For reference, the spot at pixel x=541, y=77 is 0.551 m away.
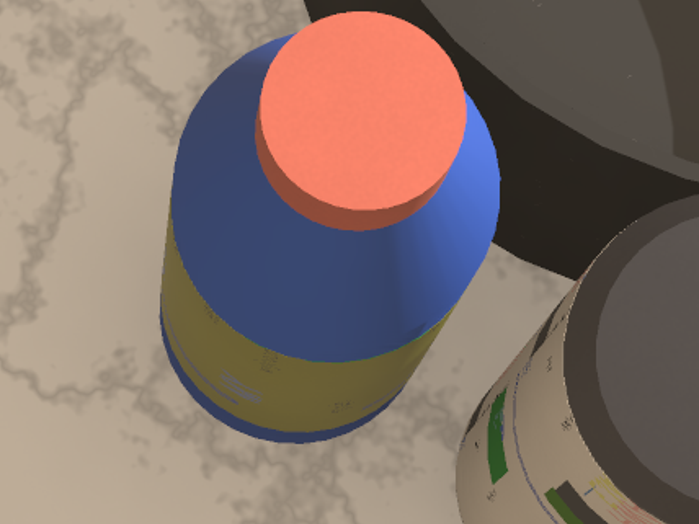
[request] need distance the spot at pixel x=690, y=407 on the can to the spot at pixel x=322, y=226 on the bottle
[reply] 0.06 m
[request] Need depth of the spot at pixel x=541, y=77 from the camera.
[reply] Using the given value, 0.551 m.
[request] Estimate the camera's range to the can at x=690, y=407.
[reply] The depth is 0.405 m.
